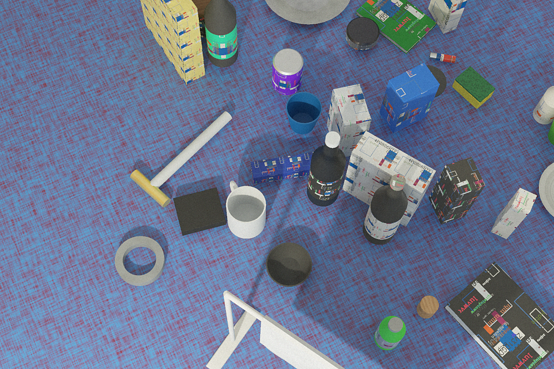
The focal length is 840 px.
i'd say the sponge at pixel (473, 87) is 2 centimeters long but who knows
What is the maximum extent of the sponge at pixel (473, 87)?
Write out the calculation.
Distance ≈ 207.7 cm
Edge pixels: (459, 74), (487, 99)
Size in the image = √((487 − 459)² + (99 − 74)²) = 38 px
Actual size = distance × size in the image / focal length = 207.7 × 38 / 840 = 9.4 cm
